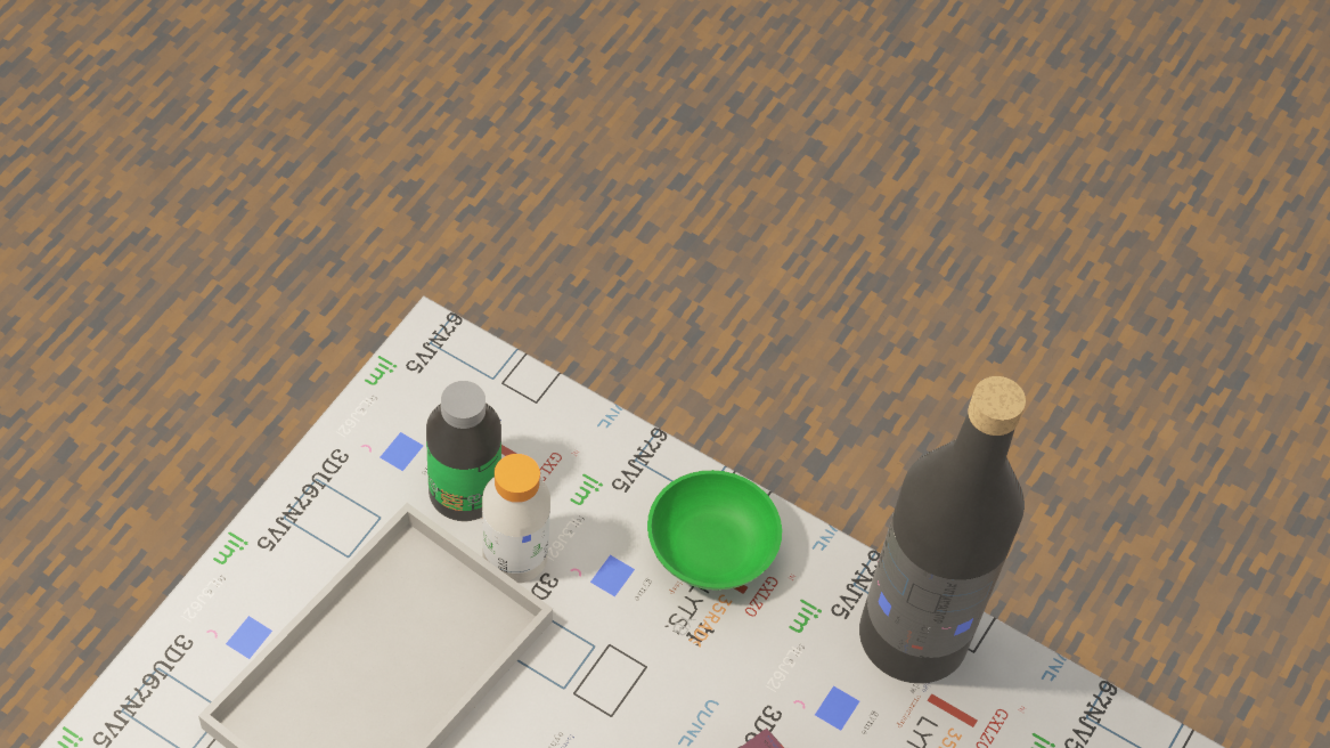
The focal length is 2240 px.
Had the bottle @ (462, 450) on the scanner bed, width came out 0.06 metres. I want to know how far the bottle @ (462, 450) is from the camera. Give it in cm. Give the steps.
Actual size ~ 6.0 cm (as stated)
Edges: (426, 450), (500, 450)
Size in pixels = 500 - 426 = 74 px
Depth = focal length * actual size / size in pixels = 2240 * 6.0 / 74 = 181.6 cm
